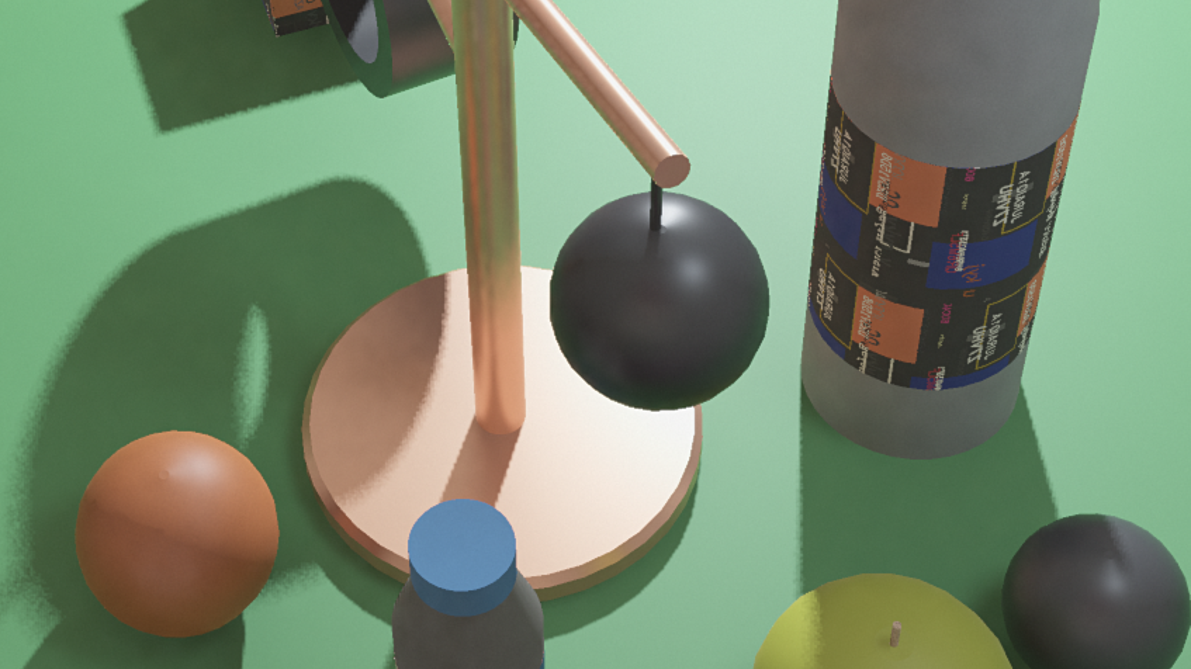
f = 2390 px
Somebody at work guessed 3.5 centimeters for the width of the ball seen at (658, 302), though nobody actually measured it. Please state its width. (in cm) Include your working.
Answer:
Depth ≈ 60.5 cm
Edges: (581, 222), (737, 378)
Span in pixels = sqrt((737 - 581)^2 + (378 - 222)^2) = 221 px
True span = depth * span in pixels / focal length = 60.5 * 221 / 2390 = 5.6 cm
